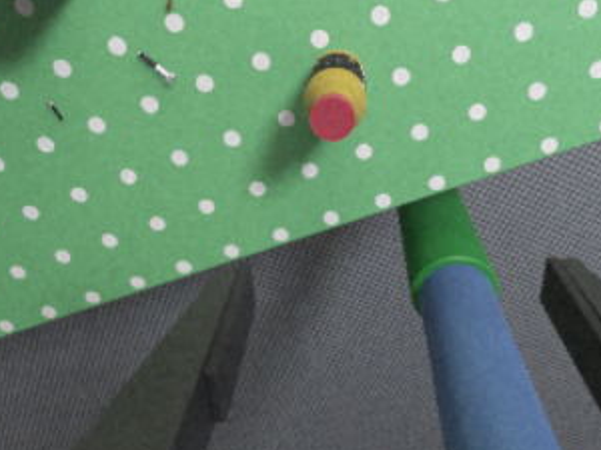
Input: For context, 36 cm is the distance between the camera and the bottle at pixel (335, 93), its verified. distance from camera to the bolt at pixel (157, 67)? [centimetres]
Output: It's 48.2 cm away.
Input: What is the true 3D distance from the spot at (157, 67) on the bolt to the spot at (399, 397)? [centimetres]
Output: I get 136.3 cm.
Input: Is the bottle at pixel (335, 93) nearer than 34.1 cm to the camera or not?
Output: No.
